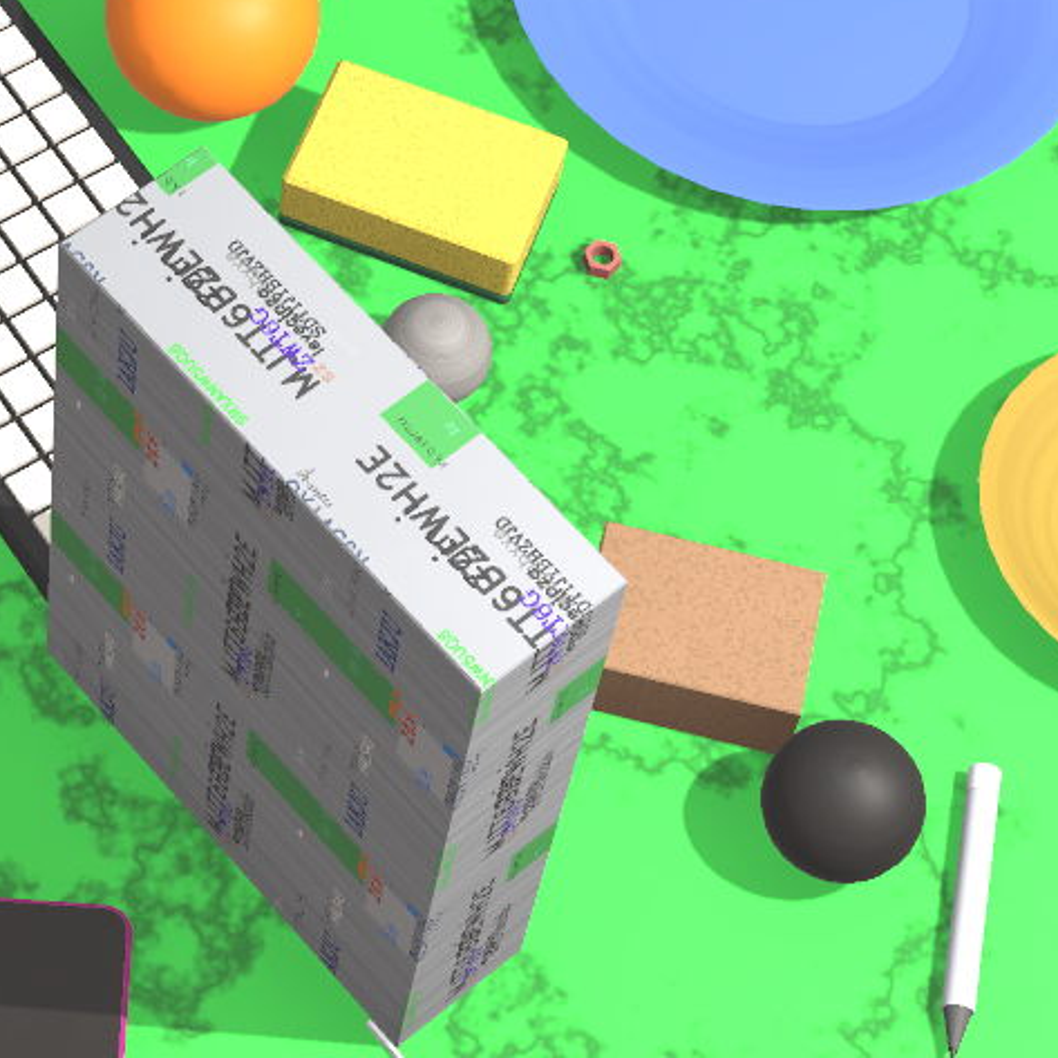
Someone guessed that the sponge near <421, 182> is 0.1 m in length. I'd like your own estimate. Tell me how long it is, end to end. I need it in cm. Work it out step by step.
Distance from the camera: about 154.4 cm
Opposite edges: (302, 137), (540, 224)
Apparent size = sqrt((540 - 302)^2 + (224 - 137)^2) = 253 px
Focal length: about 4050 px
True size = distance from the camera * apparent size / focal length = 154.4 * 253 / 4050 = 9.6 cm
